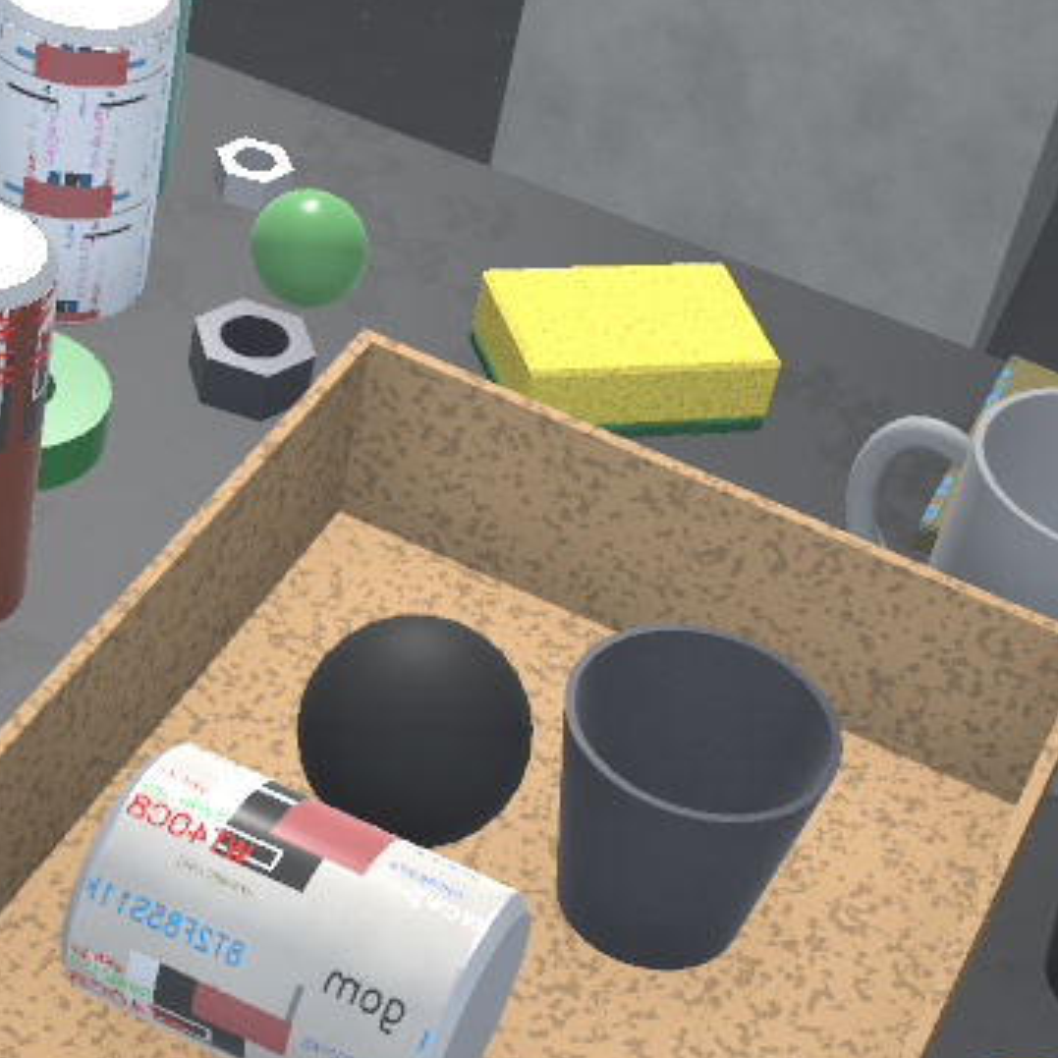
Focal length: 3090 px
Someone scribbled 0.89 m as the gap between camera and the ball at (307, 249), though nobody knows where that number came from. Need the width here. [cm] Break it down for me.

Depth ≈ 110.3 cm
Edge pixels: (267, 207), (348, 288)
Size in pixels = √((348 - 267)² + (288 - 207)²) = 115 px
Physical size = depth · size in pixels / focal length = 110.3 · 115 / 3090 = 4.1 cm
